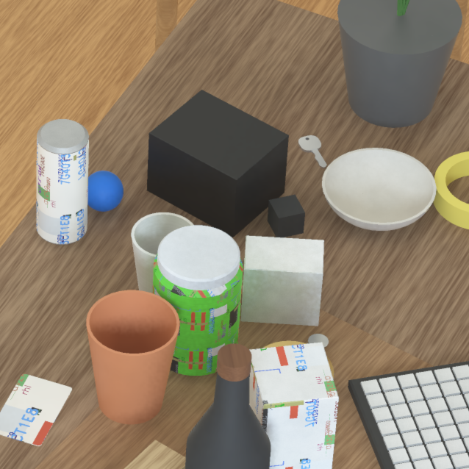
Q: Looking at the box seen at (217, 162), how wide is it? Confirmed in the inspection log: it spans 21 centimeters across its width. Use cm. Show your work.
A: True size: about 21.0 cm (given)
There's nothing to calculate: the width is 21.0 cm.
